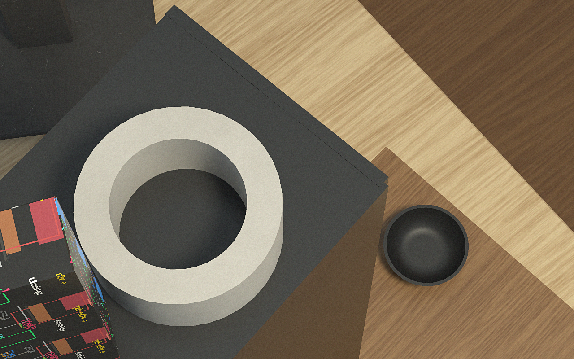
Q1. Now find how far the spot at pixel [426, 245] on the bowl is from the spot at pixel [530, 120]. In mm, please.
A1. 1080 millimetres

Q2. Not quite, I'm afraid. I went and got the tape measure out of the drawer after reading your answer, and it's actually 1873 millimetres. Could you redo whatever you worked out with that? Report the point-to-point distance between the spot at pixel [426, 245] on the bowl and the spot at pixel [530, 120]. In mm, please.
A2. 1873 millimetres

